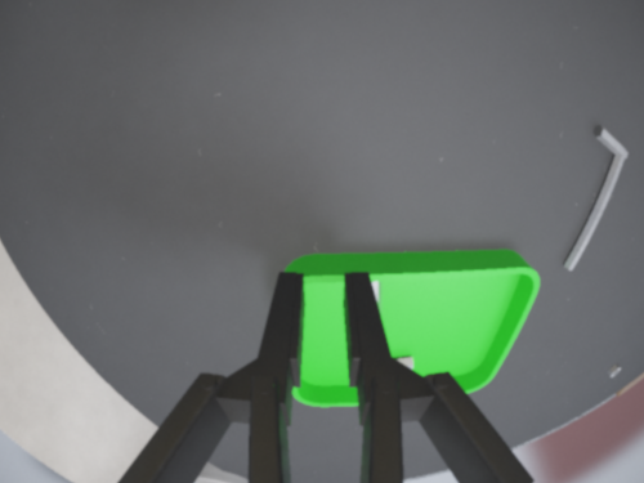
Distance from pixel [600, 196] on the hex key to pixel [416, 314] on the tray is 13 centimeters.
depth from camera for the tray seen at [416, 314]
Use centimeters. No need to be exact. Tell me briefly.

The camera is 15 centimeters from the tray seen at [416, 314].

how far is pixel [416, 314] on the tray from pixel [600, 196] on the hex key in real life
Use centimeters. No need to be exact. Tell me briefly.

It comes to 13 centimeters.

